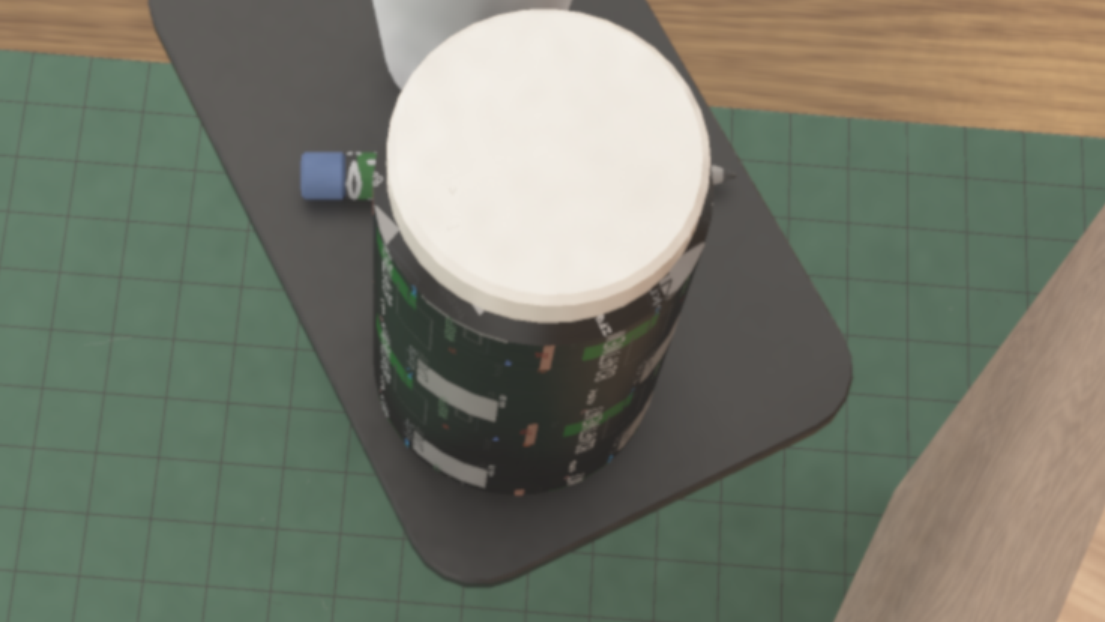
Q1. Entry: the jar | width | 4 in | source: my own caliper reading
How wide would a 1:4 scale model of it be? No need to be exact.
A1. 1 in

